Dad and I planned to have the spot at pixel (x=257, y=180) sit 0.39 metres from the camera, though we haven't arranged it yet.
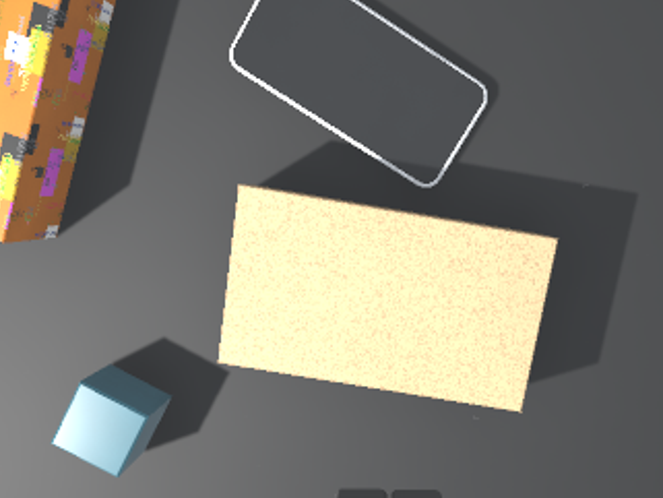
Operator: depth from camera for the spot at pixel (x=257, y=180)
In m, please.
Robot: About 0.442 metres
